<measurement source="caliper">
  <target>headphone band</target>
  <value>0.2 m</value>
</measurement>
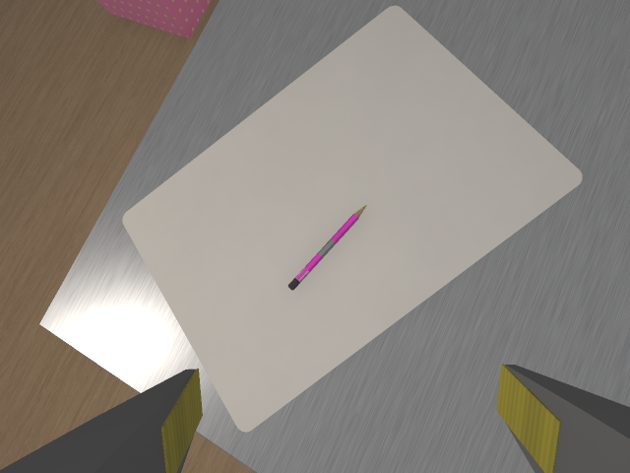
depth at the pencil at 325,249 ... 0.339 m
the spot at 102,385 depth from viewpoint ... 1.089 m
